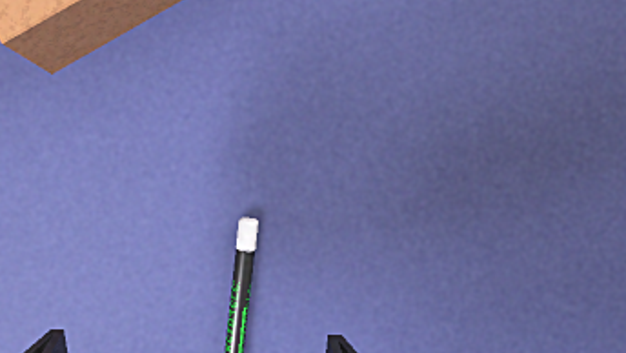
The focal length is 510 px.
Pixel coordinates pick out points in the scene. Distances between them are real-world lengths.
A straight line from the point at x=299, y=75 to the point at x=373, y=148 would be 4.4 centimeters long.
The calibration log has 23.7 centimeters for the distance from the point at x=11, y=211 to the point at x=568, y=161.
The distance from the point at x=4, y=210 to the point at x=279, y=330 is 12.6 centimeters.
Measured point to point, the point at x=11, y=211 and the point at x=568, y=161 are 23.7 centimeters apart.
